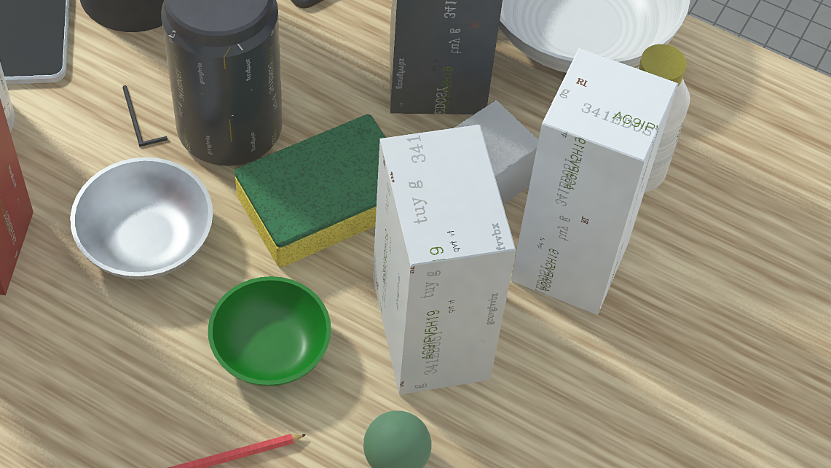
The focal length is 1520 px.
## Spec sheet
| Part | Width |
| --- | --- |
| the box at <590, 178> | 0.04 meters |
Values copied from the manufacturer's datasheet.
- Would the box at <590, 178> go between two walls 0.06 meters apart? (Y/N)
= Y
